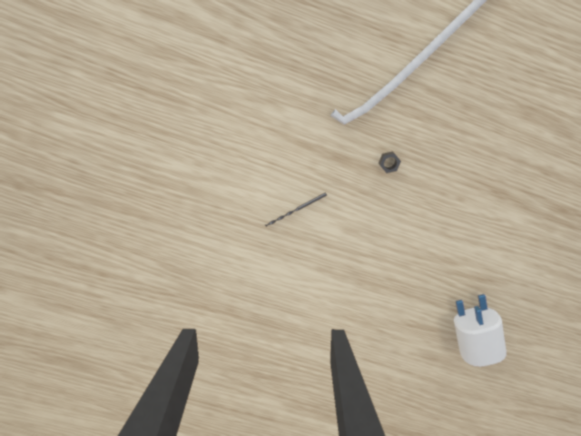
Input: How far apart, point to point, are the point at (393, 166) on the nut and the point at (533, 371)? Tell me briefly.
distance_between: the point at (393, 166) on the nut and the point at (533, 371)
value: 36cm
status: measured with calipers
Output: Based on your figure, 36cm.
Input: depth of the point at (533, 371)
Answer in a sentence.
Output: The camera is 56.9cm from the point at (533, 371).
